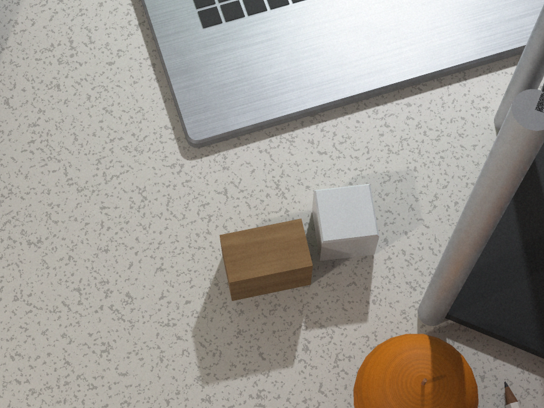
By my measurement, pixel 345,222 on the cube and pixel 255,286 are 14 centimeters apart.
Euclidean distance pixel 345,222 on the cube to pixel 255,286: 14 centimeters
